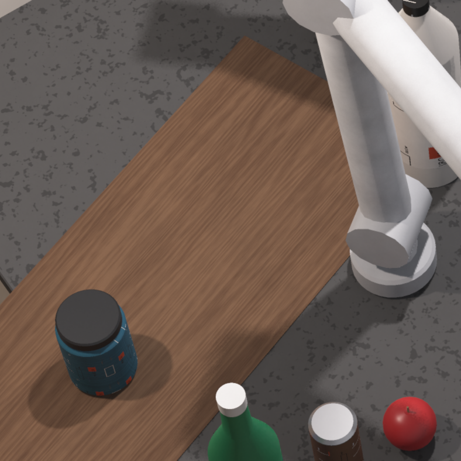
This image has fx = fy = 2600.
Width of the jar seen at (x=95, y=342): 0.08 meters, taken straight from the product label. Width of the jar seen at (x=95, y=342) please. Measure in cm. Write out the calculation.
Physical span = 8.0 cm (your figure)
Answer: 8.0 cm
